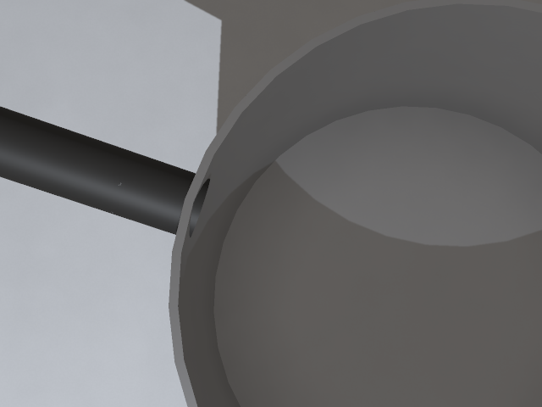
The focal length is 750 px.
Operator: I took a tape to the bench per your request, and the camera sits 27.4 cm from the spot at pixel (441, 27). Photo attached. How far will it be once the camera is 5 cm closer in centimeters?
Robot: 22.4 cm
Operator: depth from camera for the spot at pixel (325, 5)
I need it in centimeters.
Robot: about 37.7 cm
